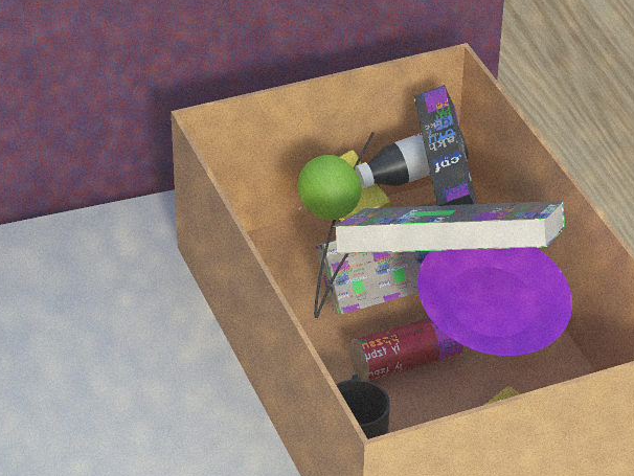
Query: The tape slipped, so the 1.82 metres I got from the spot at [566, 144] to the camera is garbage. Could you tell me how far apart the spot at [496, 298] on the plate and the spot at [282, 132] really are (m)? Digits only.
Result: 0.39
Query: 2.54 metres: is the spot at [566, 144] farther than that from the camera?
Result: Yes
